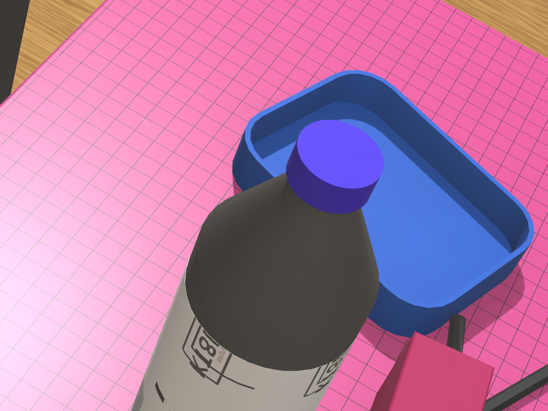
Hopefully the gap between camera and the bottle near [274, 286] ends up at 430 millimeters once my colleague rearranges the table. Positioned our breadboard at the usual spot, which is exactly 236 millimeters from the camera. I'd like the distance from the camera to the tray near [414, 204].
732 millimeters

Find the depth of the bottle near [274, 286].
477 millimeters

